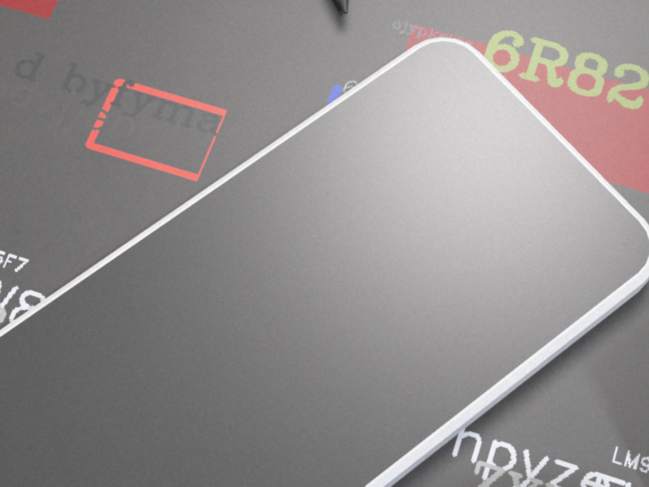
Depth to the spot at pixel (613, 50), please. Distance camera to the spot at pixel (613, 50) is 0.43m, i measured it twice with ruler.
0.43m

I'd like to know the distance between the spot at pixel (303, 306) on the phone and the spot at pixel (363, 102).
0.067m

